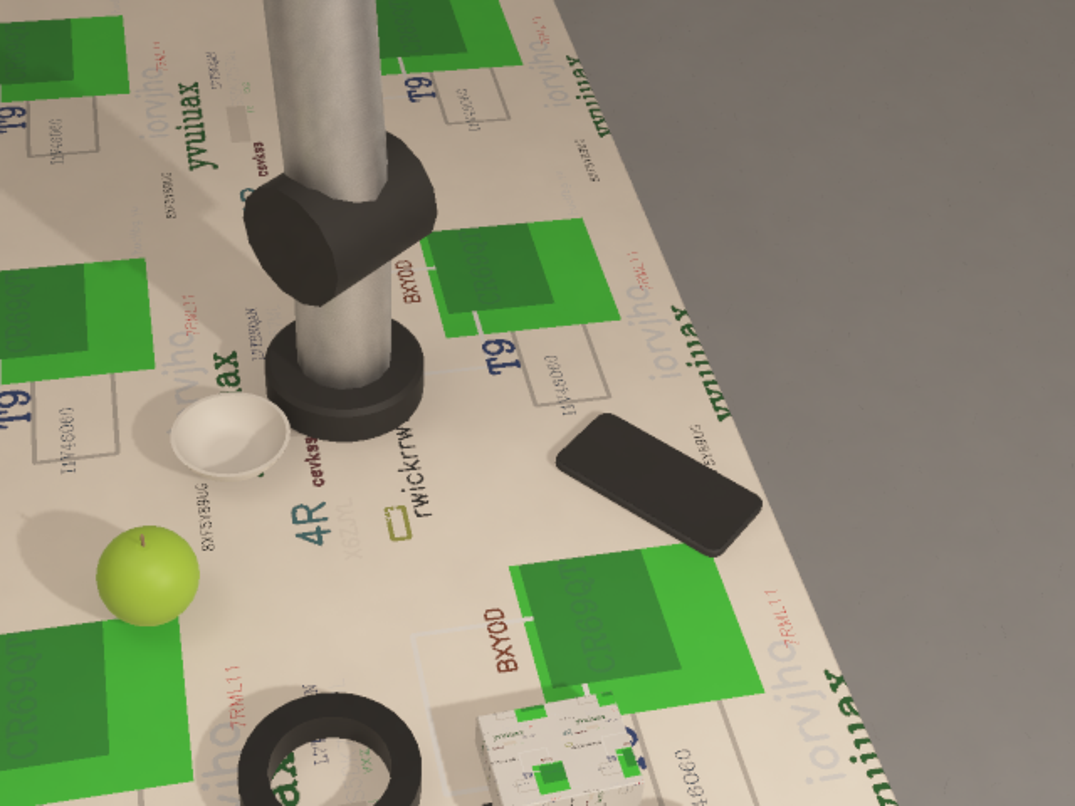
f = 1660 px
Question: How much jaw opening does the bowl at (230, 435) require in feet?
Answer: 0.3

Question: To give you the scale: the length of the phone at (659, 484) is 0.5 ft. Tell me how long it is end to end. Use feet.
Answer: 0.5

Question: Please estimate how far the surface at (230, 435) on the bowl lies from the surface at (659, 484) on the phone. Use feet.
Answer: 1.1

